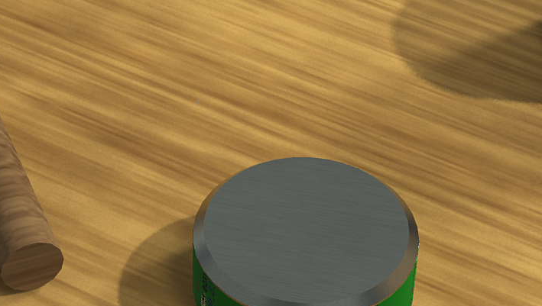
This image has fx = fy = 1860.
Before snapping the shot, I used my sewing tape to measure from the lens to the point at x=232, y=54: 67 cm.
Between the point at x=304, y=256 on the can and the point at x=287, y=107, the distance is 10.4 cm.
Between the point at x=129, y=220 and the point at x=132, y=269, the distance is 2.2 cm.
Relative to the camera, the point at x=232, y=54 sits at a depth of 67 cm.
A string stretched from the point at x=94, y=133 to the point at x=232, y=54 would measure 6.4 cm.
